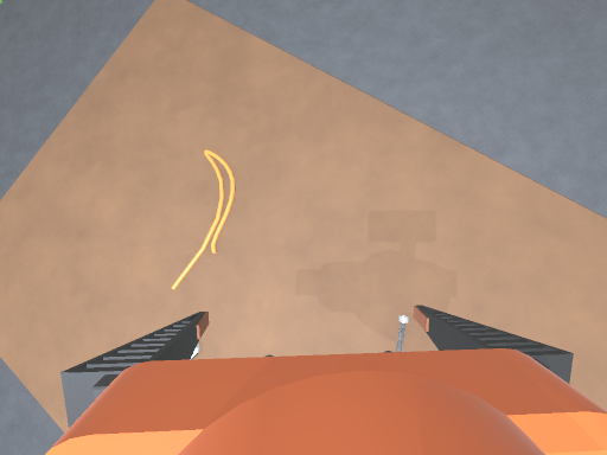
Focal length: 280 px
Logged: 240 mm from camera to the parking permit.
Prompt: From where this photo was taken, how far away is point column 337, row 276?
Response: Approx. 300 mm

